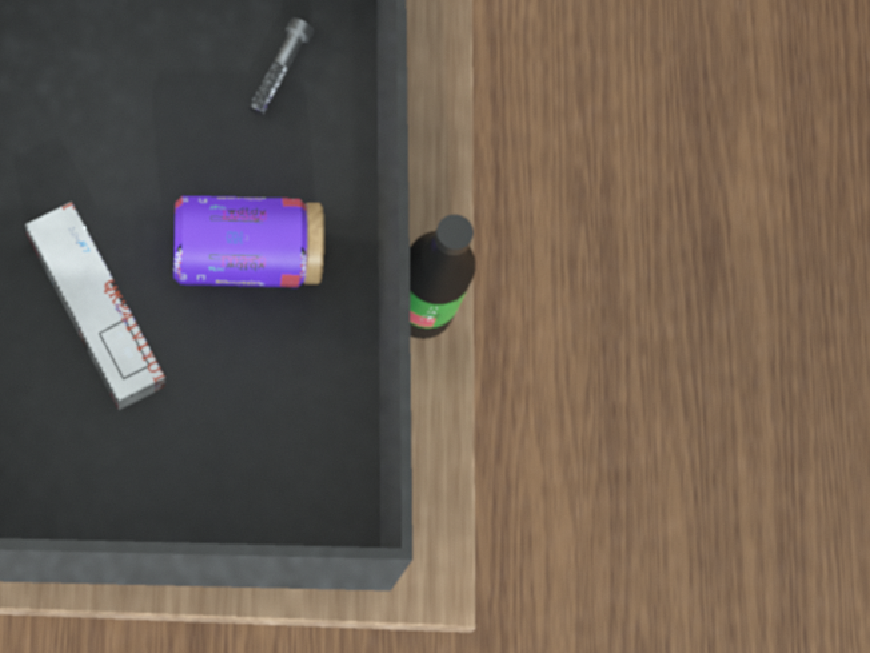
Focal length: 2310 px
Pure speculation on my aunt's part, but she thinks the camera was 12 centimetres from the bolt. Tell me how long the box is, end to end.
19 centimetres.
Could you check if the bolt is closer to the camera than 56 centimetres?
Nope.
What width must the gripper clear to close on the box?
5 centimetres.
